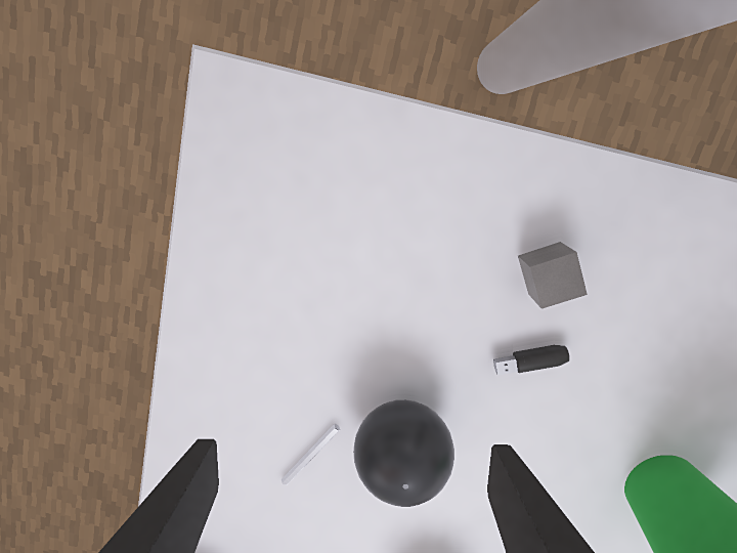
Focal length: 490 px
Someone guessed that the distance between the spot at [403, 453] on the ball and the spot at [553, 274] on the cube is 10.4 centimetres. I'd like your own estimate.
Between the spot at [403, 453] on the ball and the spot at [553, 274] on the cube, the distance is 11.9 centimetres.
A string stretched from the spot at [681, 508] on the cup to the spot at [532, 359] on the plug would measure 10.9 centimetres.
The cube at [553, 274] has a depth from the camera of 24.8 centimetres.
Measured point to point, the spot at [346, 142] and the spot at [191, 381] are 17.1 centimetres apart.
